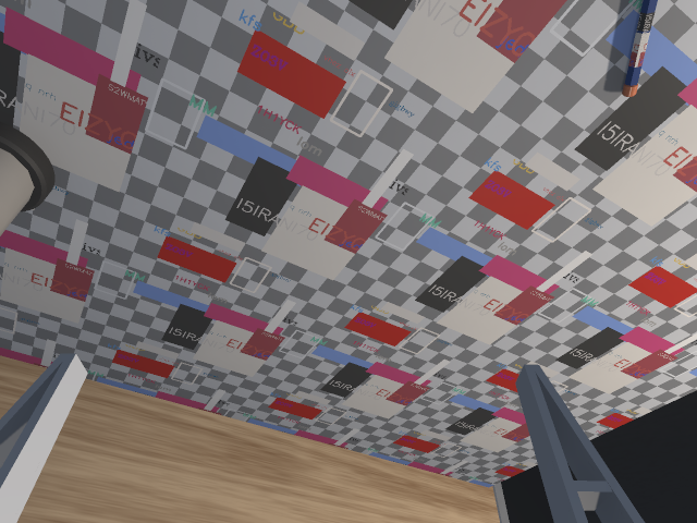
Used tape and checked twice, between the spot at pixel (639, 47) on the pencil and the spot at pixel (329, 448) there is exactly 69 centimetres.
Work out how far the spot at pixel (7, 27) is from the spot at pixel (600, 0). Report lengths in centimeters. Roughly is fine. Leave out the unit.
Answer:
41
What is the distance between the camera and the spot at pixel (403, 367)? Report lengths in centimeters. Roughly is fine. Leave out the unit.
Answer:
63
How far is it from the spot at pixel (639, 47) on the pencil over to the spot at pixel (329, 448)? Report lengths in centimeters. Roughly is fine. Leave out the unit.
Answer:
69
